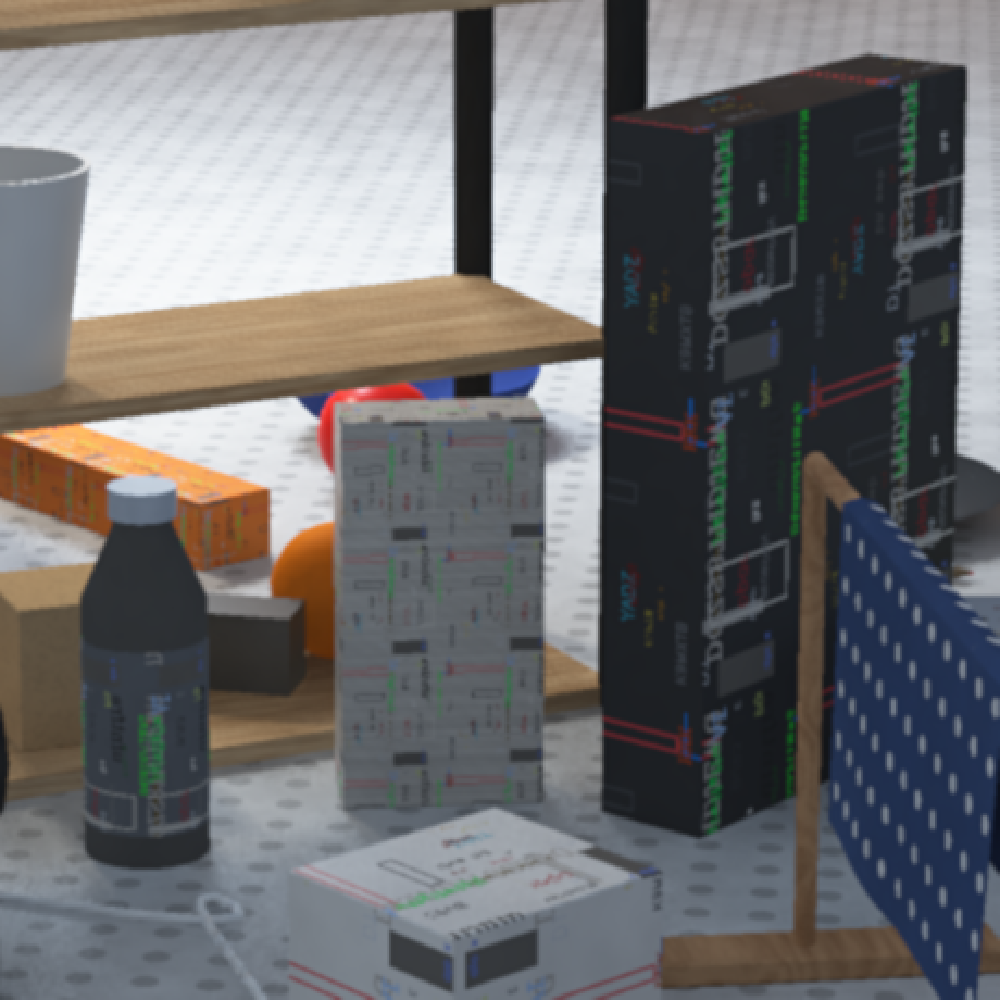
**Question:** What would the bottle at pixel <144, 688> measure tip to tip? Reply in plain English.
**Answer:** It comes to about 17 centimeters.

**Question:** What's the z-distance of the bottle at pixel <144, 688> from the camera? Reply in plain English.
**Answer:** About 189 centimeters from the camera.

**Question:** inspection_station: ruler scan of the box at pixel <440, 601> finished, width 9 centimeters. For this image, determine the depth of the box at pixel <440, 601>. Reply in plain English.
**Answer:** The depth is 189 centimeters.

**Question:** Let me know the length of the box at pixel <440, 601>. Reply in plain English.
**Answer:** 18 centimeters.

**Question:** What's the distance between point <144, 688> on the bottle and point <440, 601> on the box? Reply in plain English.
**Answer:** It comes to 15 centimeters.

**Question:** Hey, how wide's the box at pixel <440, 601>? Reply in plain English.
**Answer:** 9 centimeters

